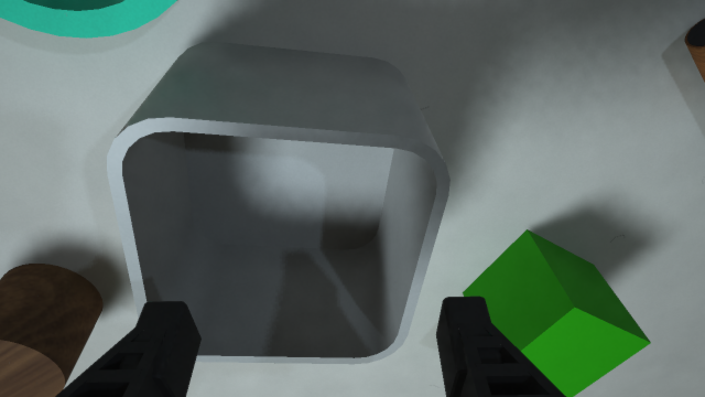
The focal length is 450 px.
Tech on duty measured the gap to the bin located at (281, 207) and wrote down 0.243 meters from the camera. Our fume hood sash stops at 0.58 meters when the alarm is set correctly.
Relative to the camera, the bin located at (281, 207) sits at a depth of 0.243 meters.
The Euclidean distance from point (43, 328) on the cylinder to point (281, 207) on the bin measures 0.135 meters.
